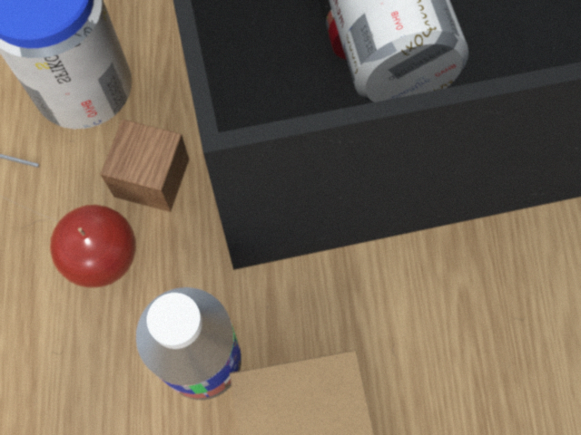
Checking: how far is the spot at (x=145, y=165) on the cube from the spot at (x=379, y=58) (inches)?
7.8in.
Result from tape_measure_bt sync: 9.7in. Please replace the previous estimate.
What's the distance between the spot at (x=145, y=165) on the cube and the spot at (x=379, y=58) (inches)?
9.7in.
